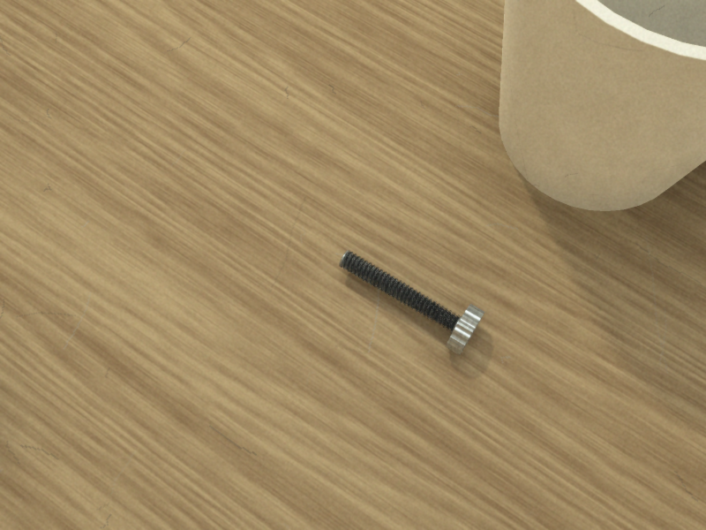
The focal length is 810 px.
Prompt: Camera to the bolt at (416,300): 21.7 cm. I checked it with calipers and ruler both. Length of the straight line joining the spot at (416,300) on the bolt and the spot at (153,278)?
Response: Straight line: 7.4 cm.

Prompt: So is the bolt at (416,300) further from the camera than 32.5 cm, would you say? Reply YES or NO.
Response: NO

